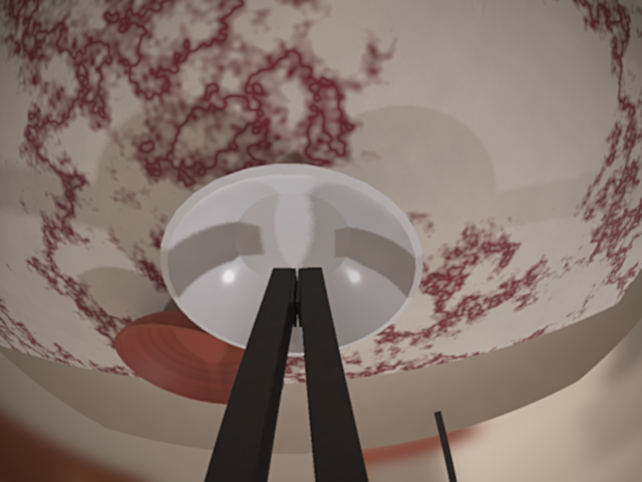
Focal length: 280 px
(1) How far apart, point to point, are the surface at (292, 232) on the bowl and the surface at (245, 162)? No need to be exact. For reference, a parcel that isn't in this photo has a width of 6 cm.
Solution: 4 cm
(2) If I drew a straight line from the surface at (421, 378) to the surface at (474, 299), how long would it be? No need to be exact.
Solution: 186 cm
